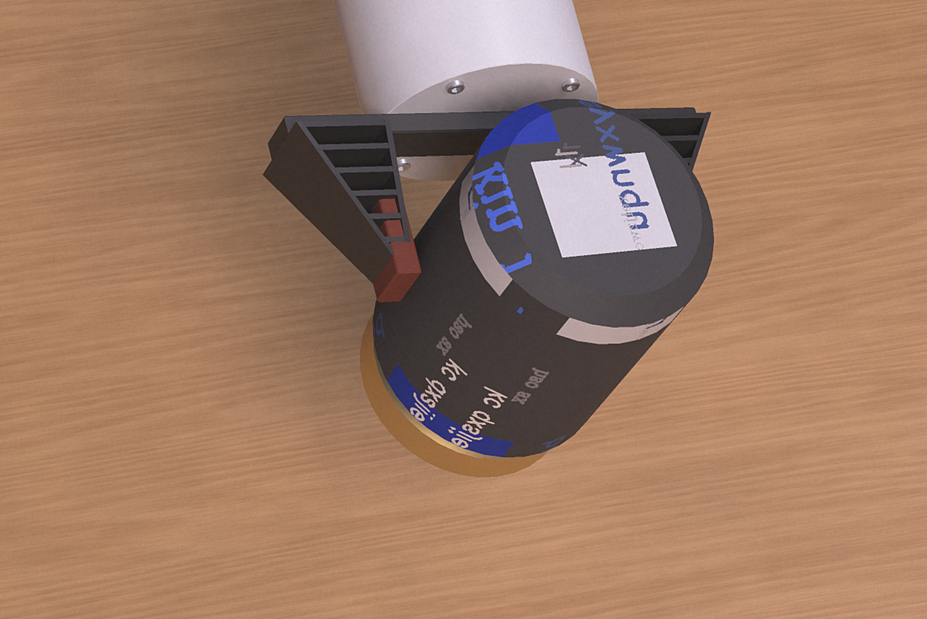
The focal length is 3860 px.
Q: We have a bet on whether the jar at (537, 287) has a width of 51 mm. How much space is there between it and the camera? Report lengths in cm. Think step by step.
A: True size ≈ 6.6 cm
Edges: (436, 208), (628, 373)
Apparent size = sqrt((628 - 436)^2 + (373 - 208)^2) = 253 px
Distance = focal length * true size / apparent size = 3860 * 6.6 / 253 = 100.7 cm
